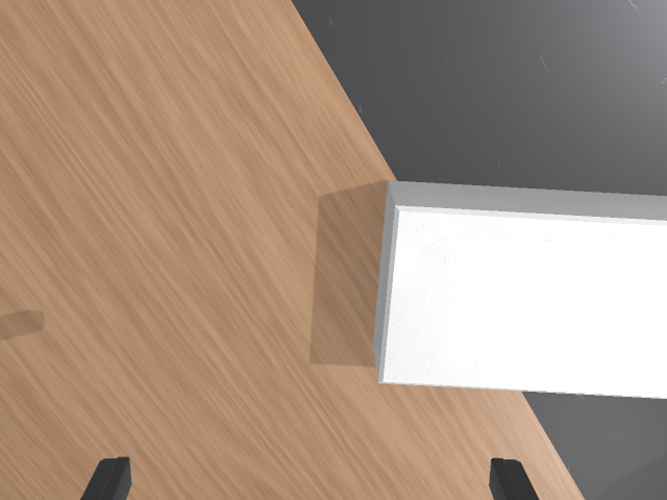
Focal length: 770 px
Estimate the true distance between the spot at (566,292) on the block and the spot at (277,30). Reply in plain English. Around 4.7 inches, point to point.
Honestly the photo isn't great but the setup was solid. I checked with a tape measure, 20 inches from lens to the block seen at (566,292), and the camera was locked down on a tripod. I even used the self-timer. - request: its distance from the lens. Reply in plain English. Using the given value, 20 inches.
